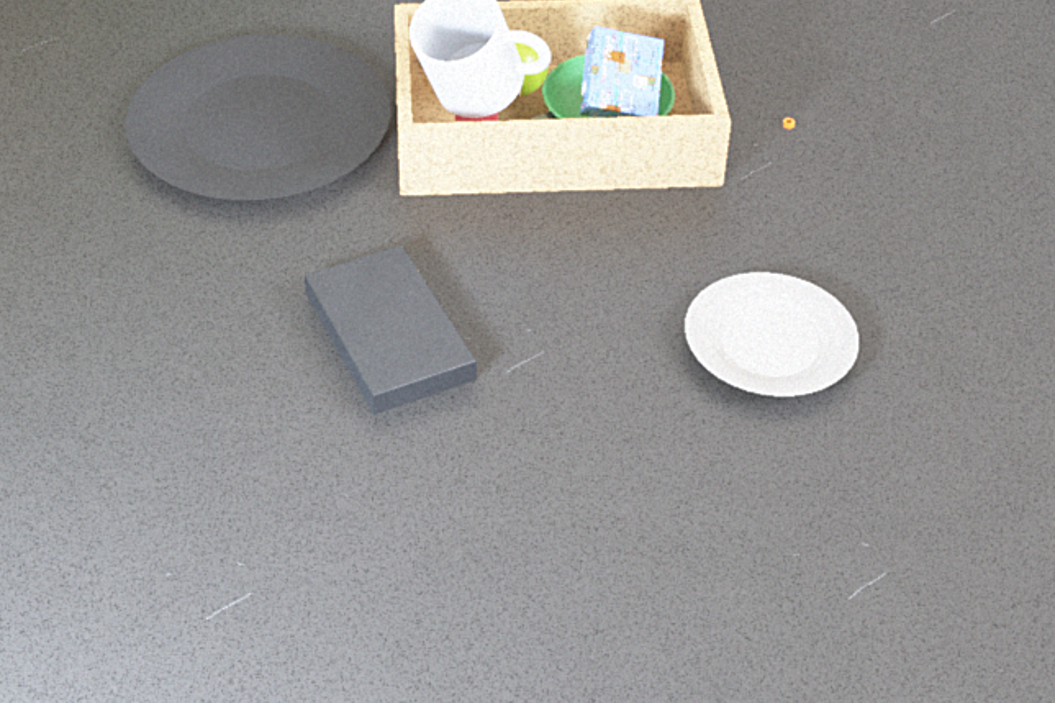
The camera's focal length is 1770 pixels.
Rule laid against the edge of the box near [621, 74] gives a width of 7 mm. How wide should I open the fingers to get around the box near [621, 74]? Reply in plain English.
I think there's been a mix-up: it looks like 7 cm, not 7 mm.
